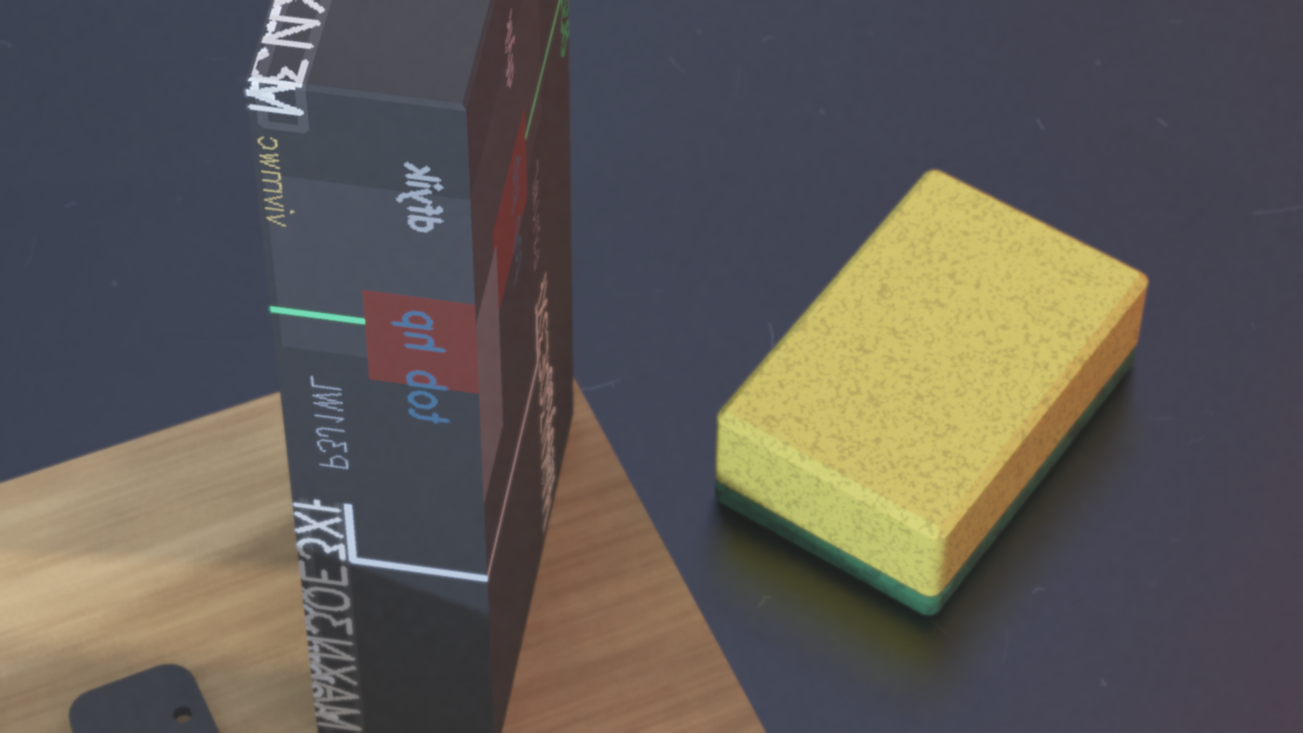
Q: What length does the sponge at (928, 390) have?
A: 91 millimeters
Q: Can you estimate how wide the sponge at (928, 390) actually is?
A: 62 millimeters
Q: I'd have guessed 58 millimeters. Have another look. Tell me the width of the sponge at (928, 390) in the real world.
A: 62 millimeters
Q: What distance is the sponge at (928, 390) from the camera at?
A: 795 millimeters
